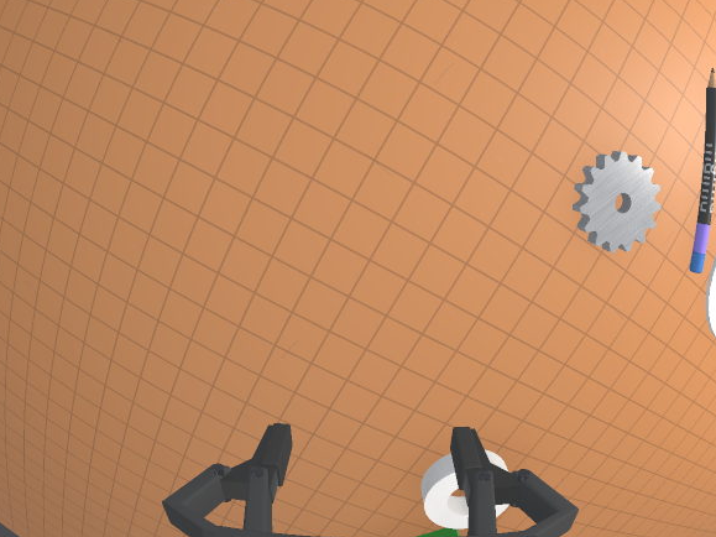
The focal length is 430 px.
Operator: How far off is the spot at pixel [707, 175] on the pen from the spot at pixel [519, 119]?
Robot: Approximately 136 mm.
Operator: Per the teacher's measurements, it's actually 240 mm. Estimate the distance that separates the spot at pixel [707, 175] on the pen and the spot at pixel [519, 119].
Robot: It comes to 240 mm.
